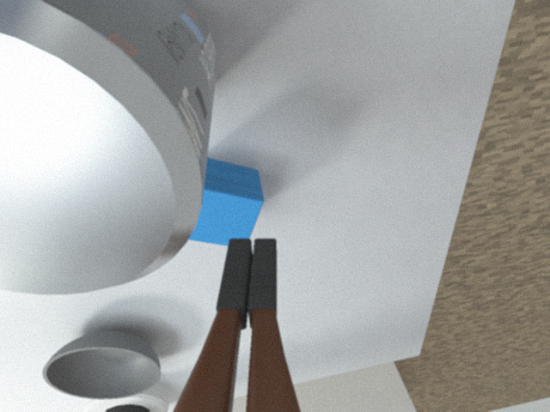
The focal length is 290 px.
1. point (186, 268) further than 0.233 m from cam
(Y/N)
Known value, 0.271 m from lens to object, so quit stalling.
Y
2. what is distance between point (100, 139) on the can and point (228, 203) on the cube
0.139 m
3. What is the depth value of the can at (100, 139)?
0.044 m
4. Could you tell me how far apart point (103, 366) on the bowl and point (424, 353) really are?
3.068 m
